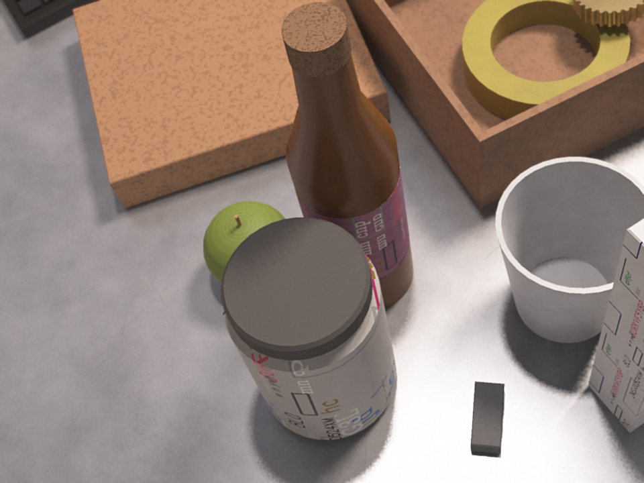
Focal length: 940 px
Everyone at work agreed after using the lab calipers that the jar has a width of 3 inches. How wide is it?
3 inches
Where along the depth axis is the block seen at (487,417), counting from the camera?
20 inches
